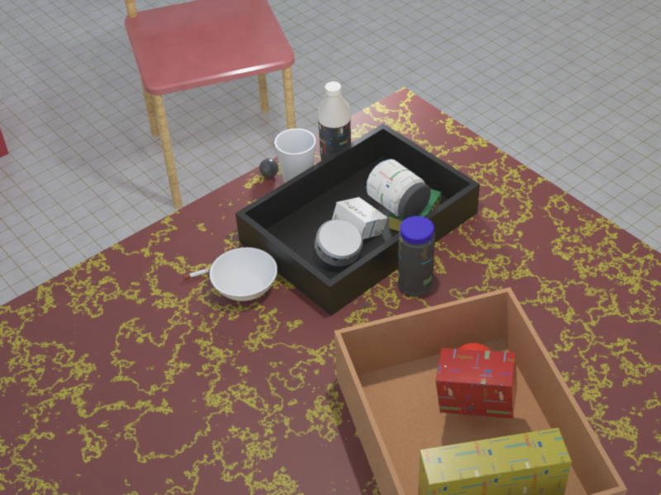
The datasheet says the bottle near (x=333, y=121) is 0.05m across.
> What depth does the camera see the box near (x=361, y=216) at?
about 1.58m
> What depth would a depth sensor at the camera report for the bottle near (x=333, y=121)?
about 1.65m
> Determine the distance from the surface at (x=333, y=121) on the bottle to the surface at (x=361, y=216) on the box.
about 0.18m
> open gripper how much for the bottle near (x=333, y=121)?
0.05m
